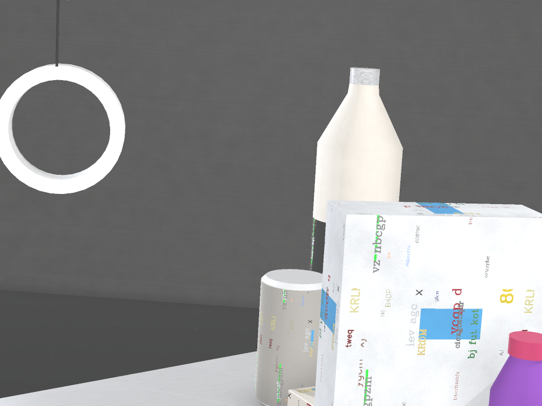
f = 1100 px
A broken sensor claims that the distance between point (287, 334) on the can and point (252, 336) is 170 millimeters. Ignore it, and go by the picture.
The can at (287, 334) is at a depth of 992 millimeters.
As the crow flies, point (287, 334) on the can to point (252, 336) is 2759 millimeters.
